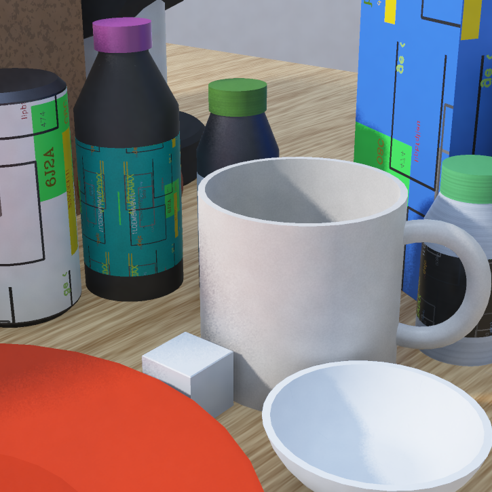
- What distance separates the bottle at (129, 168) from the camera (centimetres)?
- ~45.1 cm.
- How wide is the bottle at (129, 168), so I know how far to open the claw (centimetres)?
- ~5.4 cm.
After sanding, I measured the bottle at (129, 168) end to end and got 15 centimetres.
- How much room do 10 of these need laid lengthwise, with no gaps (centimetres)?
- 150 cm.
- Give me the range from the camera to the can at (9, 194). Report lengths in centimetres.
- ~42.6 cm.
